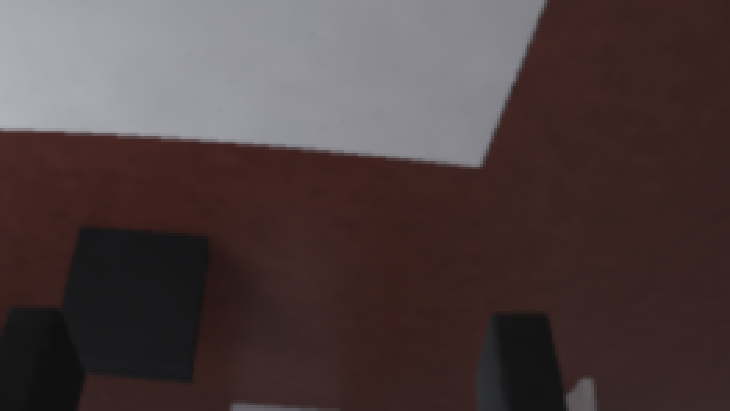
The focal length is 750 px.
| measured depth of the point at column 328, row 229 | 175.8cm. |
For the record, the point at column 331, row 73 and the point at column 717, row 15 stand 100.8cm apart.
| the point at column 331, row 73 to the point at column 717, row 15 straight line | 100.8cm. |
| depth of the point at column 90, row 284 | 162.5cm. |
